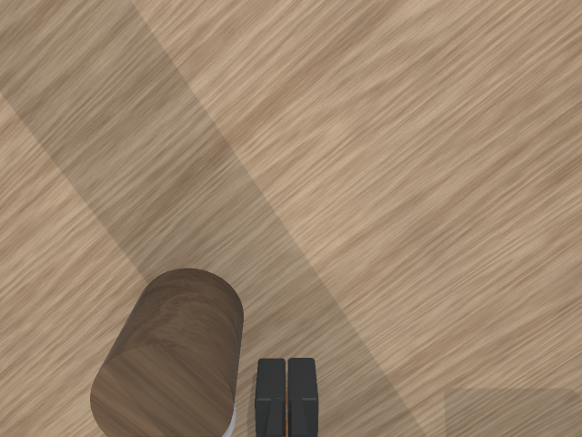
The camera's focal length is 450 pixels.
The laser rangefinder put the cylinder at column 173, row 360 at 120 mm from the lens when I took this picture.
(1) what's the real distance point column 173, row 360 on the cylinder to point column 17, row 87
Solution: roughly 95 mm
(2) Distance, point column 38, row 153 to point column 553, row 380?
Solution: roughly 210 mm
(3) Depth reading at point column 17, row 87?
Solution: roughly 138 mm
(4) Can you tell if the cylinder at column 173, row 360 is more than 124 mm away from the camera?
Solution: no
